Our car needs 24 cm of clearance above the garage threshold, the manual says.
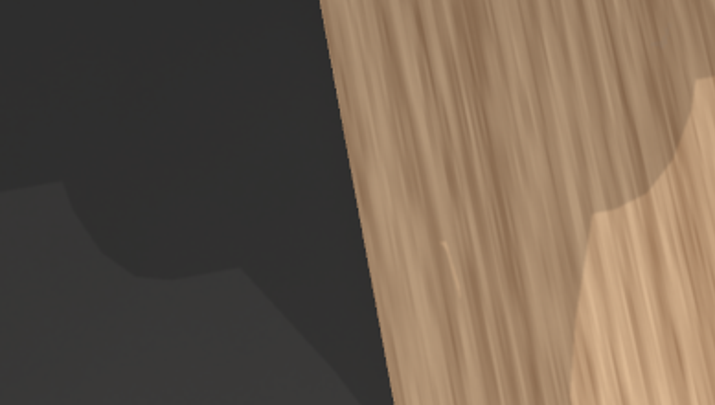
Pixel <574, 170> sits 17.5 cm from the camera.
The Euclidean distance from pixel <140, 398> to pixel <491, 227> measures 4.9 cm.
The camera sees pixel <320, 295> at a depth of 17.3 cm.
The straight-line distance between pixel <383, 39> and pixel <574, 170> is 3.1 cm.
